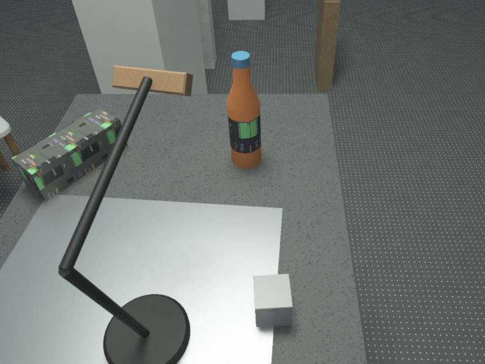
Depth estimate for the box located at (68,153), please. It's 31 in away.
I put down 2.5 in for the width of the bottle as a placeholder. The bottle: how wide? About 2.3 in across.
